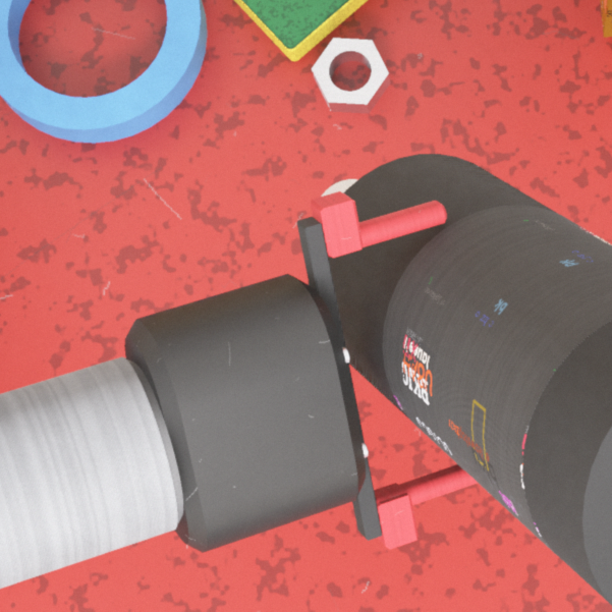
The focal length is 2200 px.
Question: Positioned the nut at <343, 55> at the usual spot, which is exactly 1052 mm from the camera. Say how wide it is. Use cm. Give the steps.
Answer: Distance from the camera = 105.2 cm (from the question)
Opposite edges: (320, 91), (381, 60)
Size in pixels = sqrt((381 - 320)^2 + (91 - 60)^2) = 68 px
Real size = distance from the camera * size in pixels / focal length = 105.2 * 68 / 2200 = 3.3 cm
